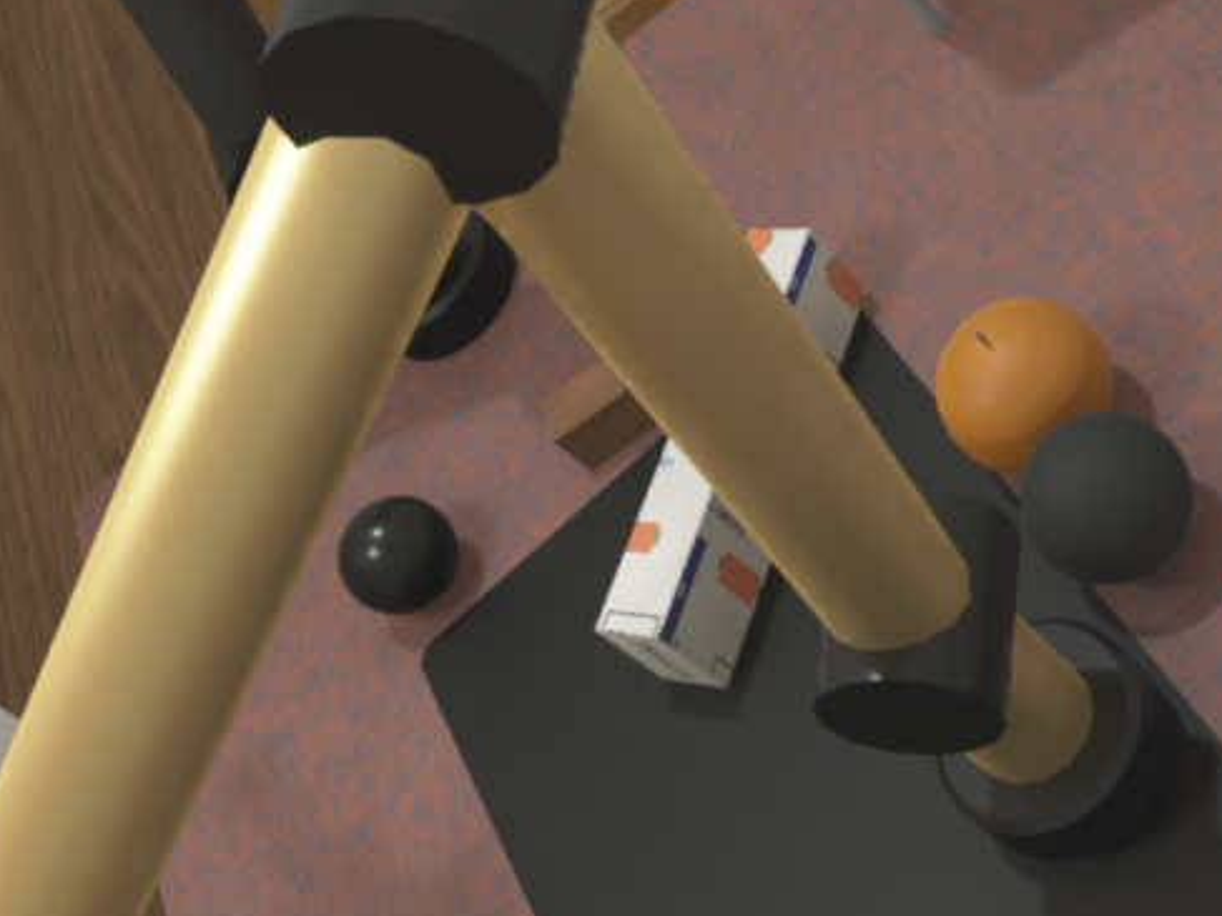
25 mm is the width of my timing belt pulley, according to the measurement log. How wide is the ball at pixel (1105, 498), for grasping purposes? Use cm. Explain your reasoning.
Distance ≈ 78.9 cm
Edges: (1020, 498), (1193, 498)
Size in the image = 1193 - 1020 = 173 px
Focal length ≈ 2110 px
Physical size = distance * size in the image / focal length = 78.9 * 173 / 2110 = 6.5 cm
